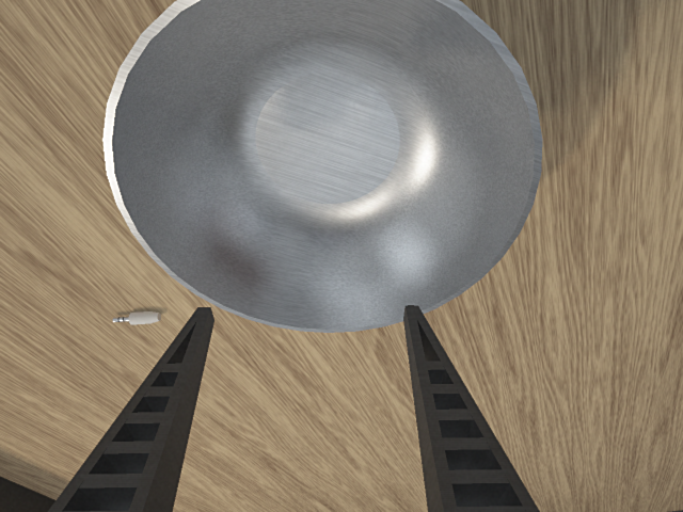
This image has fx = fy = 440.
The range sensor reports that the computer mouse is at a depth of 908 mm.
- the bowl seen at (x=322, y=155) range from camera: 230 mm
